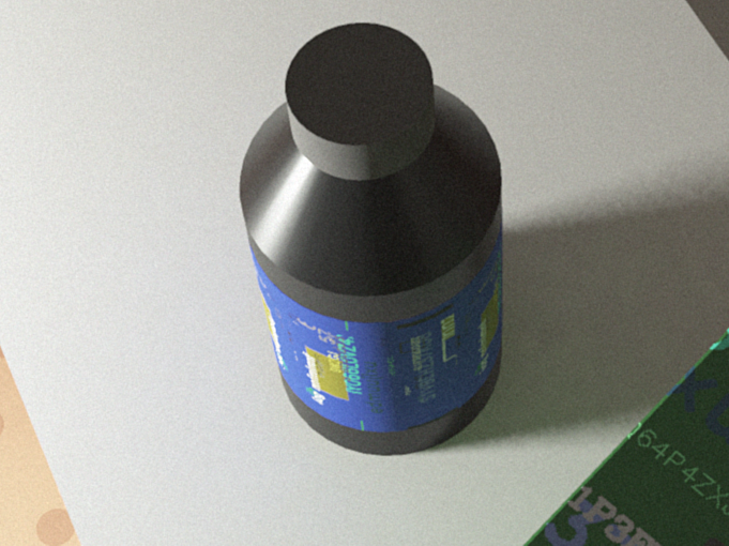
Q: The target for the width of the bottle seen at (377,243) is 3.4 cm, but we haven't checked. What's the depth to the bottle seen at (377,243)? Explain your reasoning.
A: Physical size ≈ 5.5 cm
Opposite edges: (248, 239), (501, 239)
Size in the image = 501 - 248 = 253 px
Focal length ≈ 1840 px
Depth = focal length × physical size / size in the image = 1840 × 5.5 / 253 = 40.0 cm
